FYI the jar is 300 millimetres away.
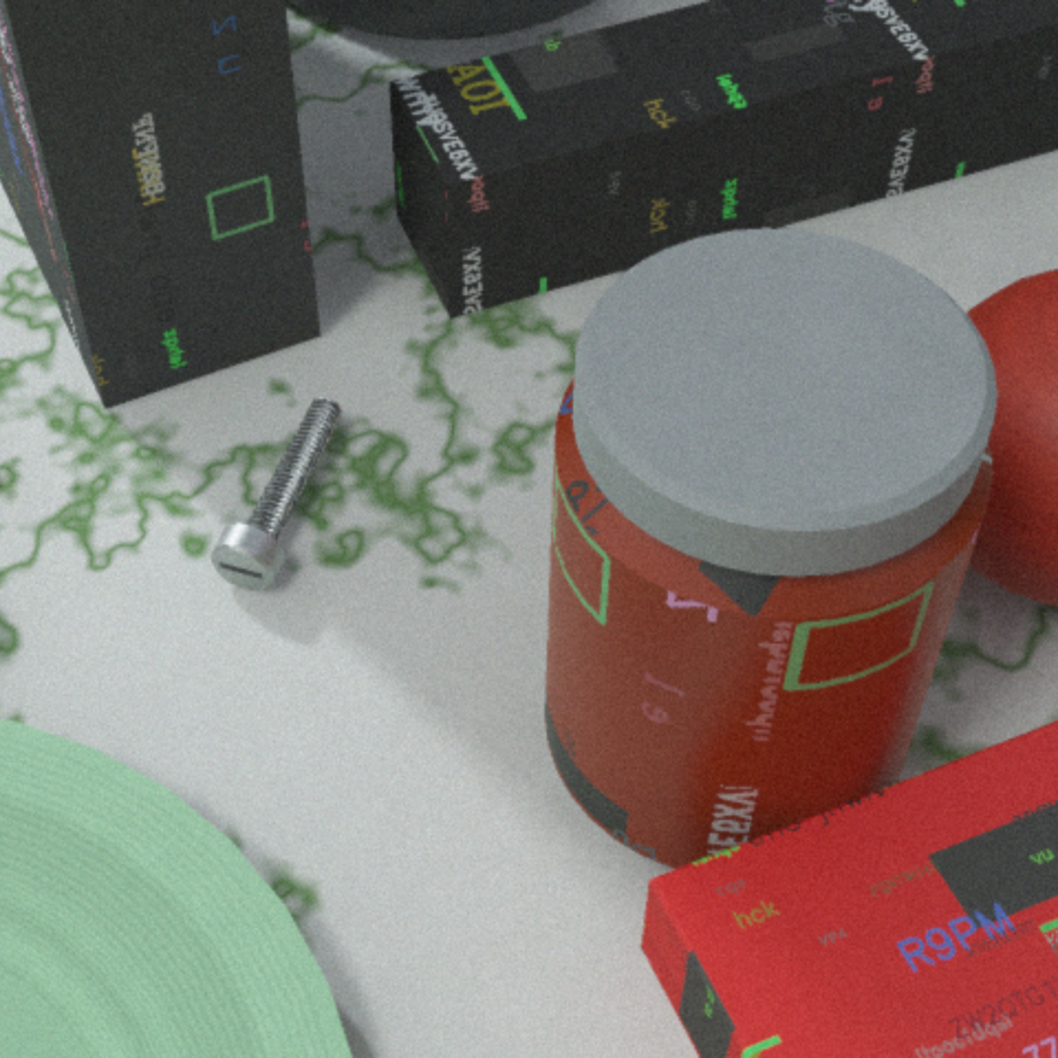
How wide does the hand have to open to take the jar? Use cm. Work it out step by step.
Depth = 30.0 cm (from the question)
Edge pixels: (552, 541), (968, 557)
Size in pixels = √((968 - 552)² + (557 - 541)²) = 416 px
Focal length ≈ 1850 px
Physical size = depth × size in pixels / focal length = 30.0 × 416 / 1850 = 6.7 cm
